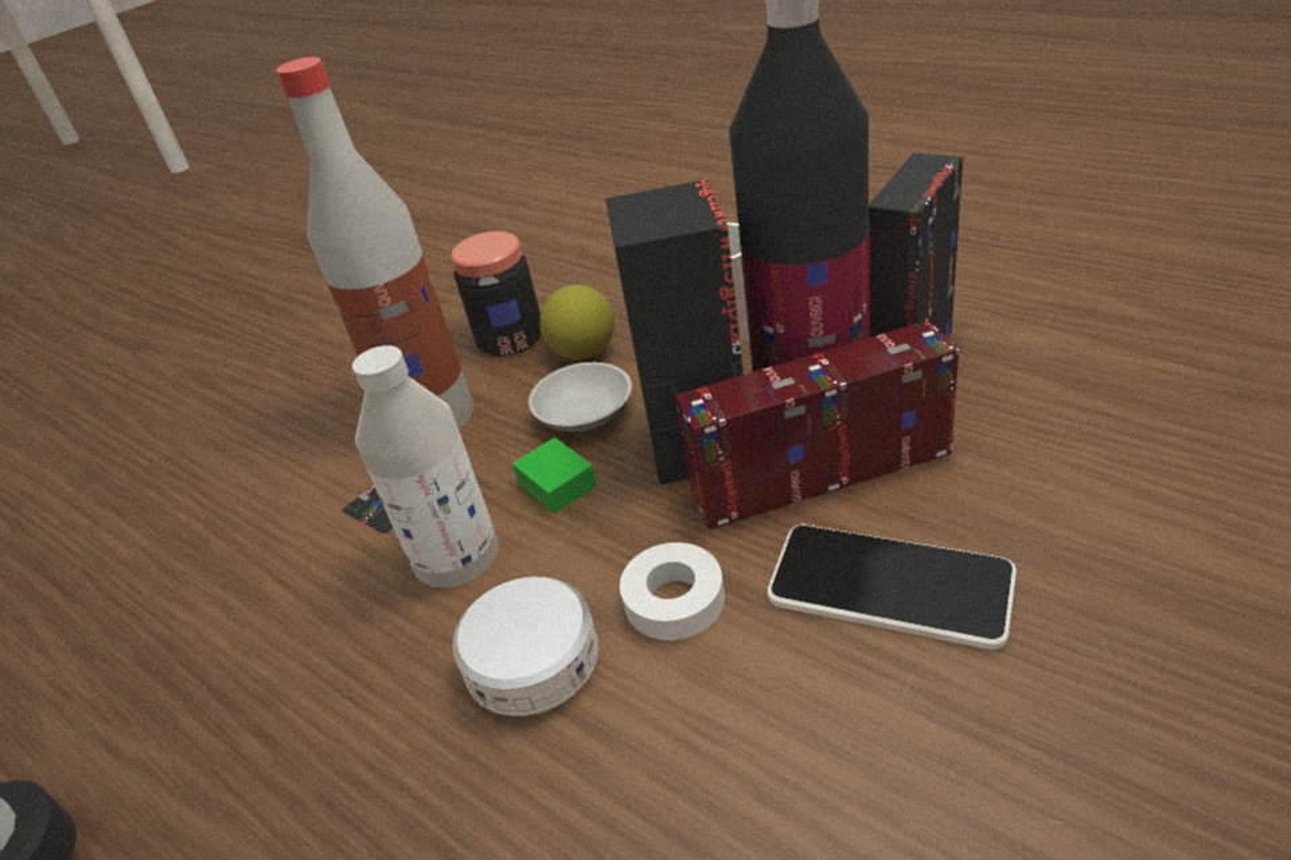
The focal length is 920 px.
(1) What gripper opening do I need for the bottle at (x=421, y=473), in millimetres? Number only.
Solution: 61
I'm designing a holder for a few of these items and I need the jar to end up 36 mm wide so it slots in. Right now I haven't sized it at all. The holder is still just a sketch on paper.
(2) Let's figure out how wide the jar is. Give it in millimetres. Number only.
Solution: 64
